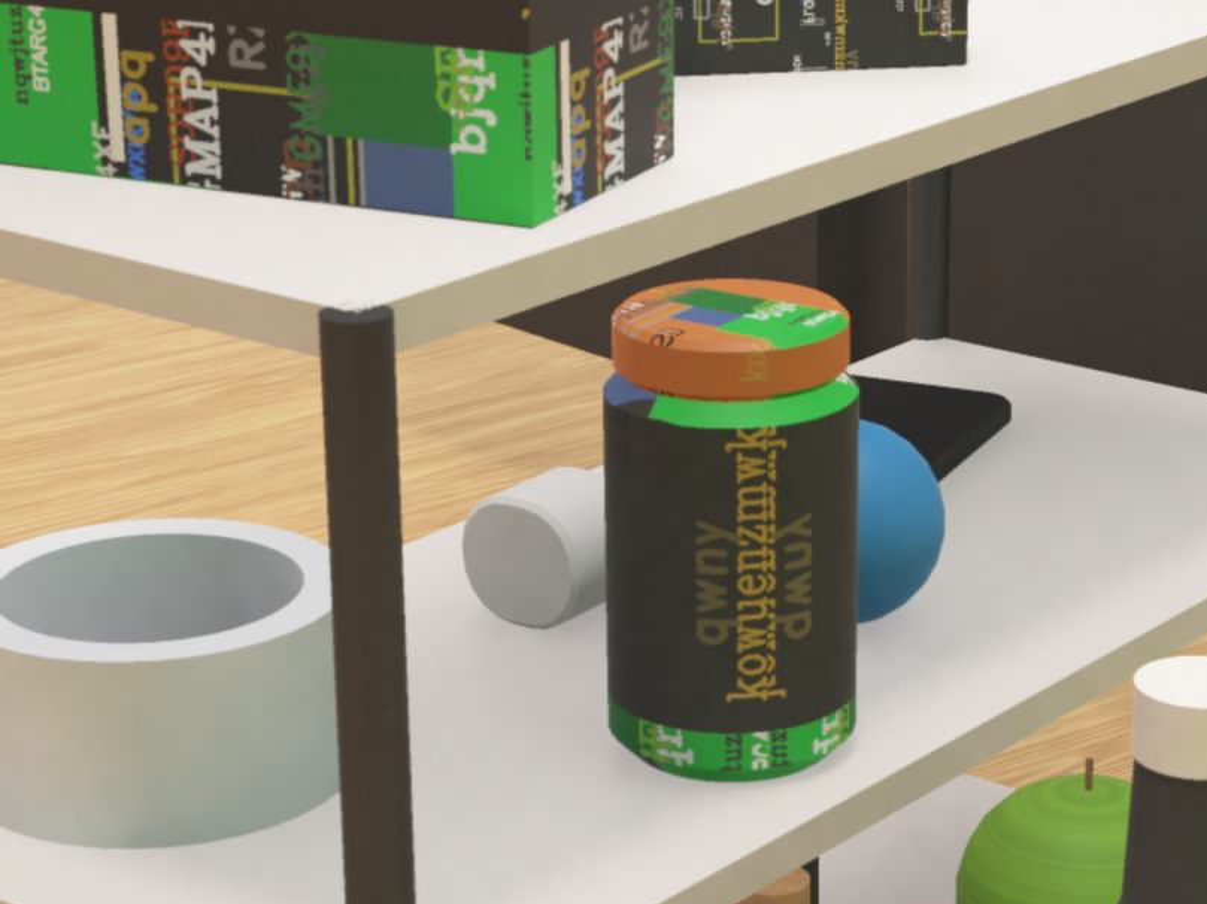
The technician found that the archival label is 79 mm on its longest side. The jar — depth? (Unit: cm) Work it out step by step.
Physical size ~ 12.4 cm
Endpoints: (731, 279), (731, 782)
Size in the image = 782 - 279 = 503 px
Focal length ~ 3500 px
Depth = focal length * physical size / size in the image = 3500 * 12.4 / 503 = 86.3 cm
